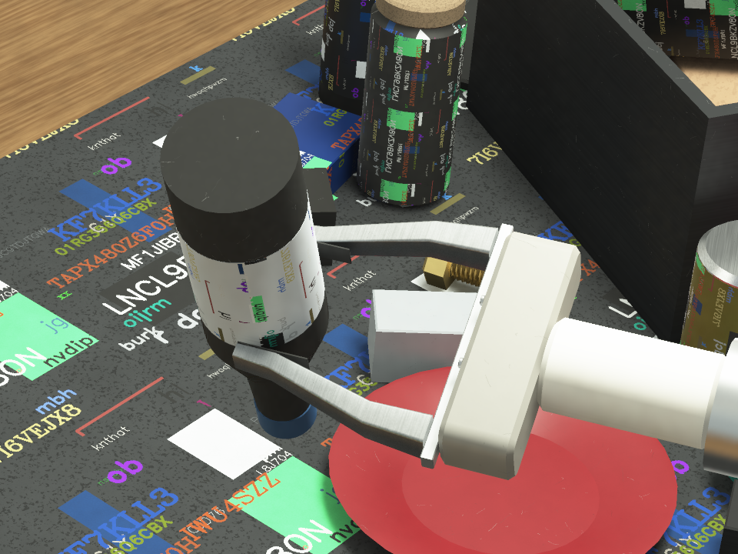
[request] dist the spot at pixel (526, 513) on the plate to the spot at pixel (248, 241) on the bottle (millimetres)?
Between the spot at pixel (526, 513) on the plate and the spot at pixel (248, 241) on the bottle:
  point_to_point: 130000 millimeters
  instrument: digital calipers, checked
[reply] Roughly 419 millimeters. The 130000 millimeters figure must have the wrong number or unit.
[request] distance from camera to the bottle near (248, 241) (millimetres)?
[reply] 1139 millimeters
